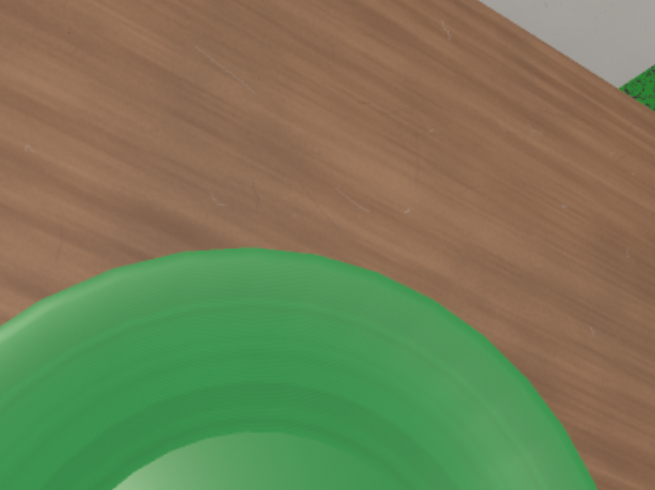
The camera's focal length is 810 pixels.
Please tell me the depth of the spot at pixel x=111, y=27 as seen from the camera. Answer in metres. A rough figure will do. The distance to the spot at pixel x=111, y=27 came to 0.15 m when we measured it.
0.15 m
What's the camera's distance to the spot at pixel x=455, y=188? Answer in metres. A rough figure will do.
0.17 m
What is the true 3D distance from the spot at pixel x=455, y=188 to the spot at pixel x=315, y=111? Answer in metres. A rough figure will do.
0.03 m
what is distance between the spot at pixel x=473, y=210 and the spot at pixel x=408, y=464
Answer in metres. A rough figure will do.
0.06 m
